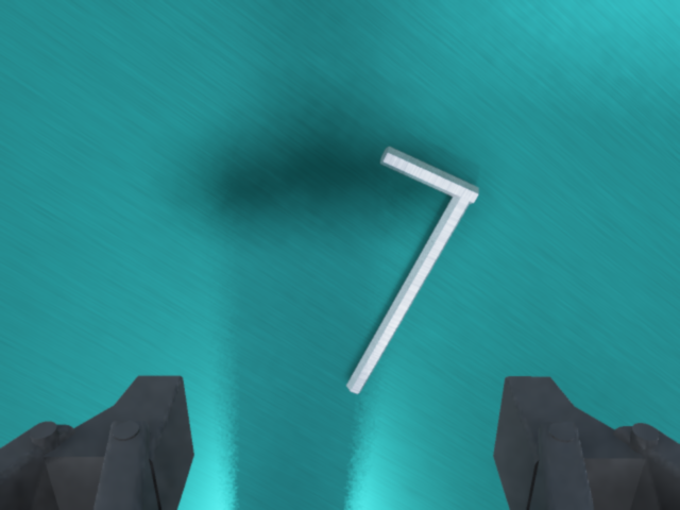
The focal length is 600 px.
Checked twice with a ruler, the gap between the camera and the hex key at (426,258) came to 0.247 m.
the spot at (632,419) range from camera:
0.293 m
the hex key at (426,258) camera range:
0.247 m
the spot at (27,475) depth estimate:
0.135 m
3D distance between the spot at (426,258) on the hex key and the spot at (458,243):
0.016 m
